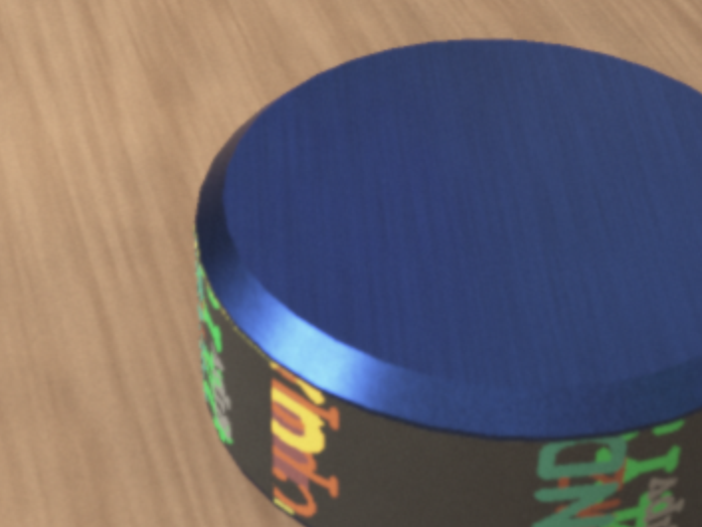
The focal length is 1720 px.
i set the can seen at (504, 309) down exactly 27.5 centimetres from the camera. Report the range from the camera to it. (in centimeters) 27.5
